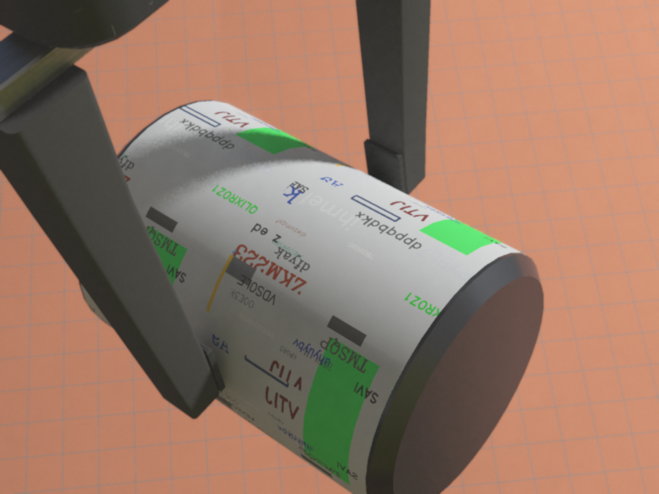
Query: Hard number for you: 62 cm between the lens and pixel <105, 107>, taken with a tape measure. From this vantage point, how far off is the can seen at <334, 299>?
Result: 23 cm
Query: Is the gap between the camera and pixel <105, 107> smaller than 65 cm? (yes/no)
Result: Yes
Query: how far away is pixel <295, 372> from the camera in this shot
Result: 23 cm
